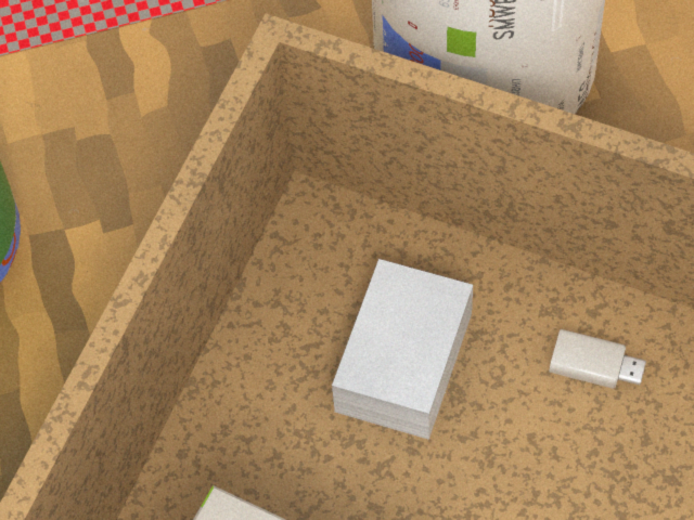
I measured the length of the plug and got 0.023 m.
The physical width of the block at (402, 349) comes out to 0.027 m.
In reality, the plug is 0.012 m wide.
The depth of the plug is 0.487 m.
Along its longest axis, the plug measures 0.023 m.
